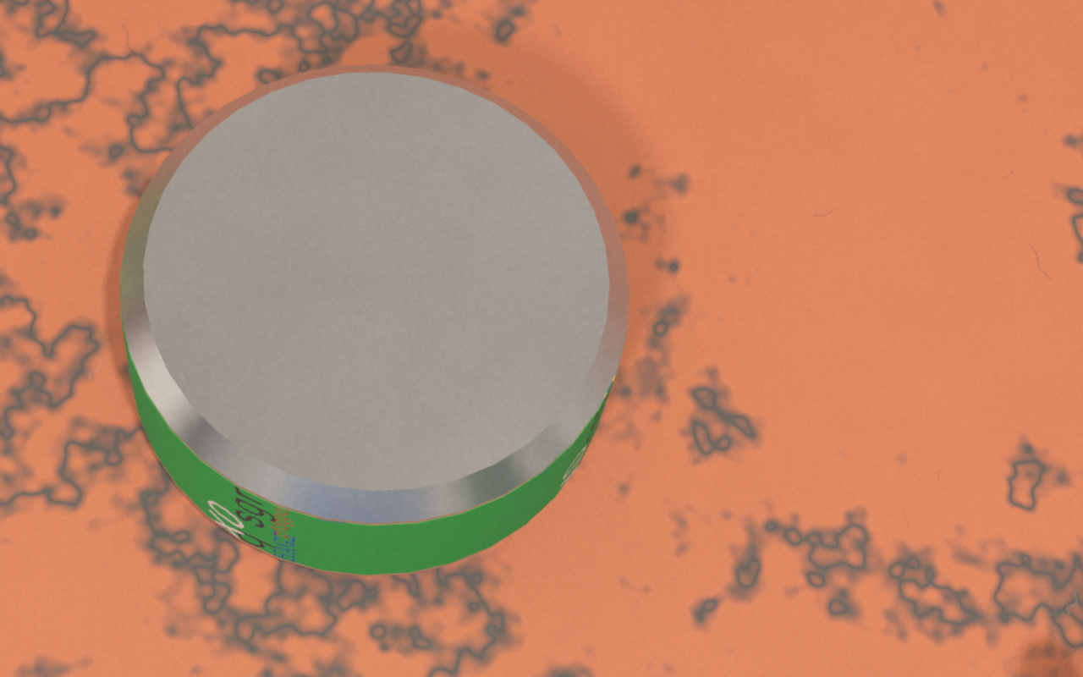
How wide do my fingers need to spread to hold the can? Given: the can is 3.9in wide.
3.9in
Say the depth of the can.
16.6in
